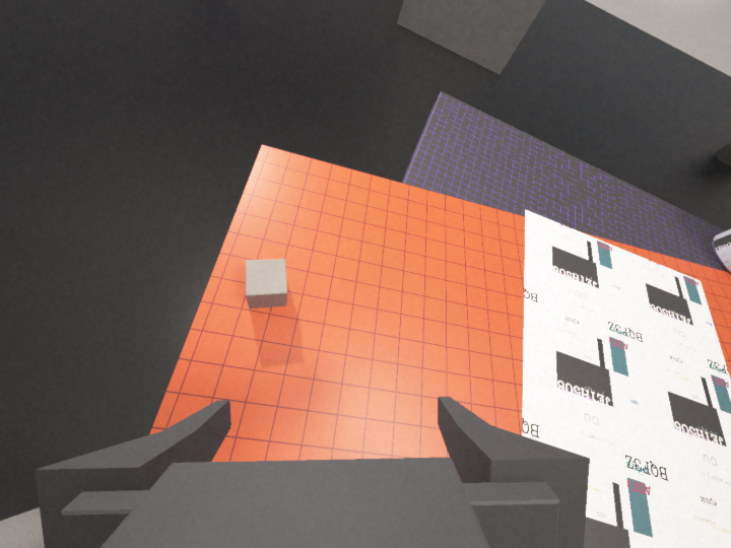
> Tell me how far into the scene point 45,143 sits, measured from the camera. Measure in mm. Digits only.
1098
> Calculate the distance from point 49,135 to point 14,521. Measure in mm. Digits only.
1242
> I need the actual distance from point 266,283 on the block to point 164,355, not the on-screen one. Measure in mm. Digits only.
926
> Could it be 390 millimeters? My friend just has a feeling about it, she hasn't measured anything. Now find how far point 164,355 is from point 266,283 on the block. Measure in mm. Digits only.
926
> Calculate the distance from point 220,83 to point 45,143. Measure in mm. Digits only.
712
